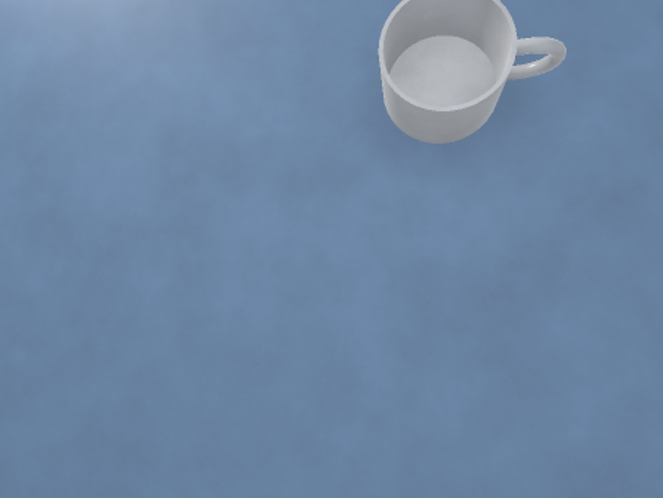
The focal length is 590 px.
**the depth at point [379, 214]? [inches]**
18.3 in

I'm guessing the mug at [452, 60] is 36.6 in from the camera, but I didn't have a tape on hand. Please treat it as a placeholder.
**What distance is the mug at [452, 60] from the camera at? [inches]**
18.3 in

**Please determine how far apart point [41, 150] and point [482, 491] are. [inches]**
18 in

